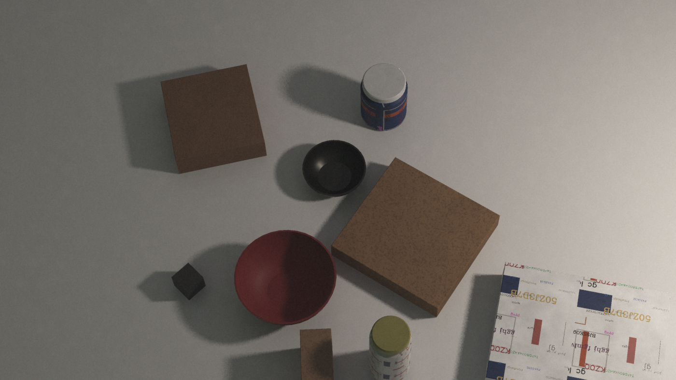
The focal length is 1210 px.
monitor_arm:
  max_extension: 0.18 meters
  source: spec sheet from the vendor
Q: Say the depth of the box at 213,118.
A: about 2.16 meters
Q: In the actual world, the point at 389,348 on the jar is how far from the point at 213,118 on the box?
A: about 0.57 meters
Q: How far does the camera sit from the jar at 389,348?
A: about 1.85 meters
